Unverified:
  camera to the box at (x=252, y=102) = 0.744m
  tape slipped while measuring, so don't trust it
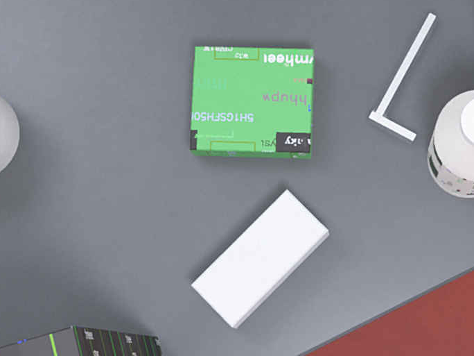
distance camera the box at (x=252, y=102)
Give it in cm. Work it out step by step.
Physical size ≈ 8.3 cm
Endpoints: (192, 100), (312, 103)
Size in pixels = sqrt((312 - 192)^2 + (103 - 100)^2) = 120 px
Focal length ≈ 1390 px
Distance = focal length * physical size / size in pixels = 1390 * 8.3 / 120 = 96.1 cm
